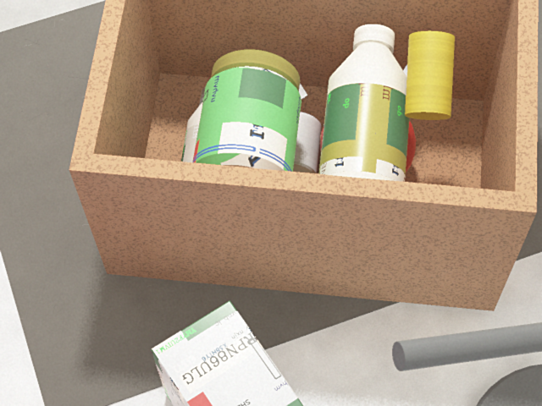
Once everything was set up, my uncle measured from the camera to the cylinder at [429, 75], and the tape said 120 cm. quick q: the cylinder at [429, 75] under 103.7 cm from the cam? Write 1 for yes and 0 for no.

0

